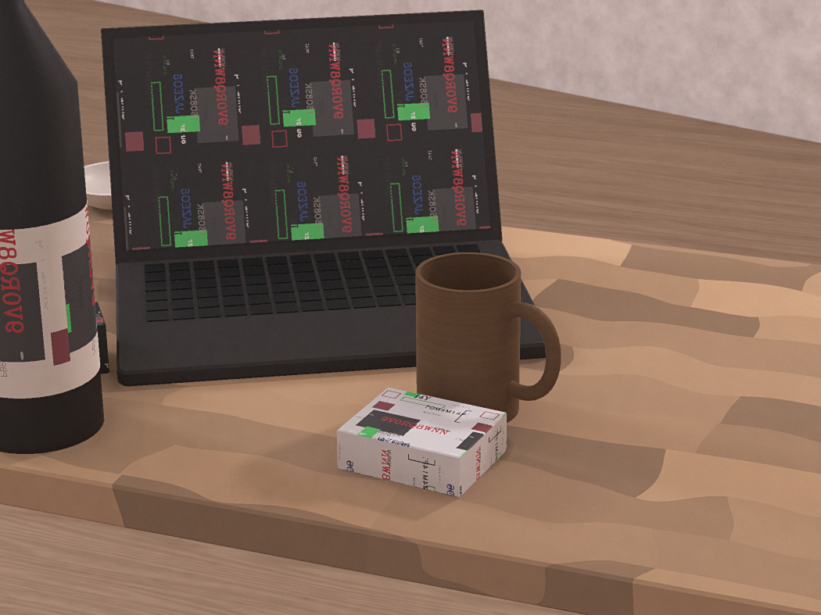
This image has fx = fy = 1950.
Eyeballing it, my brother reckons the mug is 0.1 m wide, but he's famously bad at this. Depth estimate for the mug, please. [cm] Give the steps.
Physical size ≈ 9.4 cm
Endpoints: (416, 337), (558, 337)
Size in pixels = 558 - 416 = 142 px
Depth = focal length * physical size / size in pixels = 1950 * 9.4 / 142 = 129.1 cm
